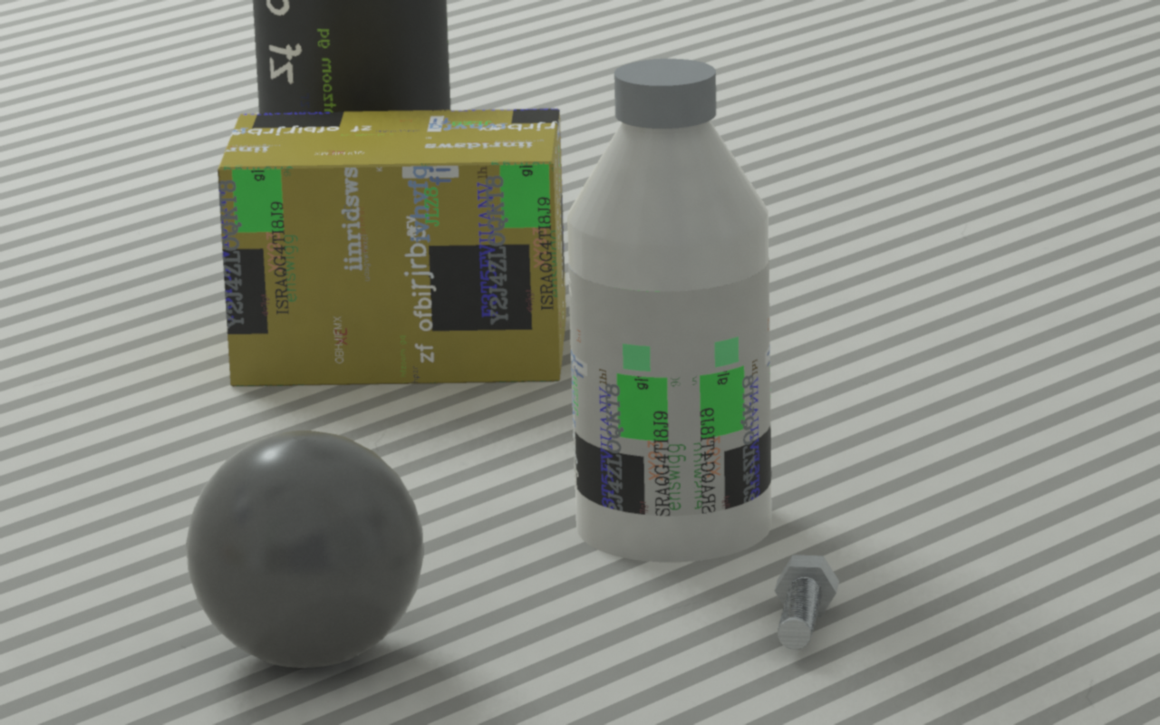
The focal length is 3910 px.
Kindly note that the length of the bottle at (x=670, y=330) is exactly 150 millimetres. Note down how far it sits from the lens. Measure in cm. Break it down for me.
Real size = 15.0 cm (given)
Edge pixels: (664, 59), (674, 561)
Apparent size = sqrt((674 - 664)^2 + (561 - 59)^2) = 502 px
Depth = focal length * real size / apparent size = 3910 * 15.0 / 502 = 116.8 cm
